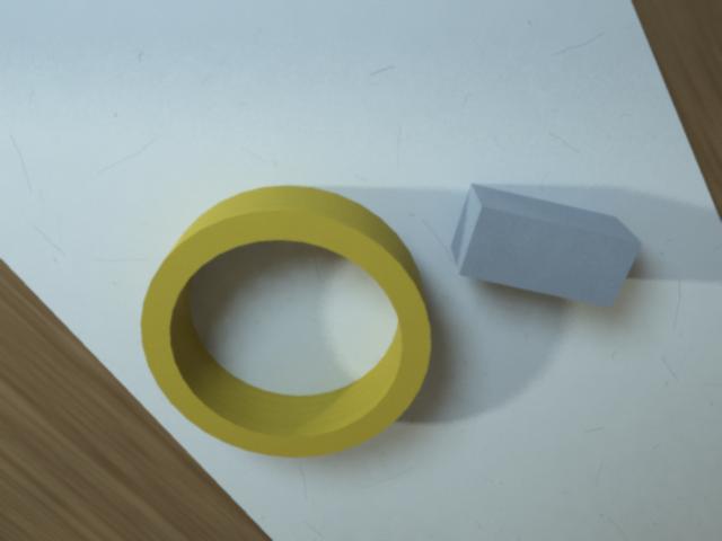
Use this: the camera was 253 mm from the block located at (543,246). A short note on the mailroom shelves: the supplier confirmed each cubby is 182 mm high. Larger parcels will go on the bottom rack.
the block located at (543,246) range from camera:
253 mm
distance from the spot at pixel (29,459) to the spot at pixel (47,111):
202 mm
